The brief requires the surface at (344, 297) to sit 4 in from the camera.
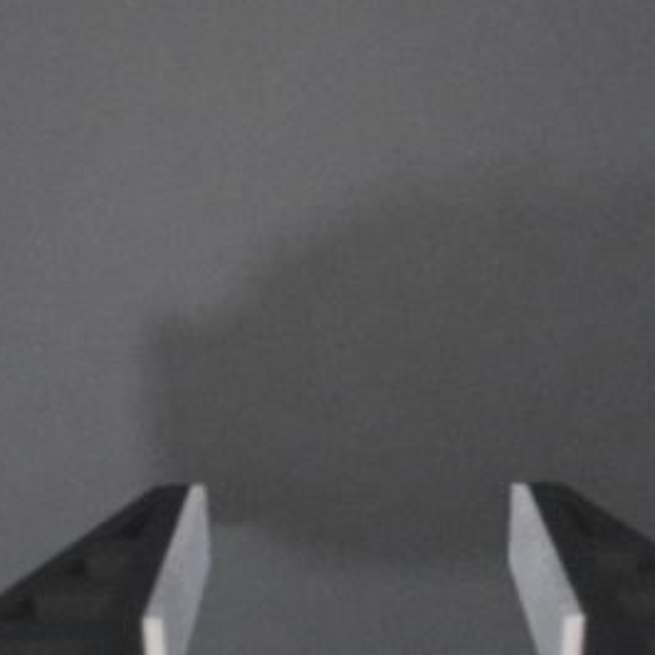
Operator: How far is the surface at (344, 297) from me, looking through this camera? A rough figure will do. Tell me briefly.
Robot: Close to 5 in.
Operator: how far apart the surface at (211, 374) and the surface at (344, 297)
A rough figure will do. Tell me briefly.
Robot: ~1 in
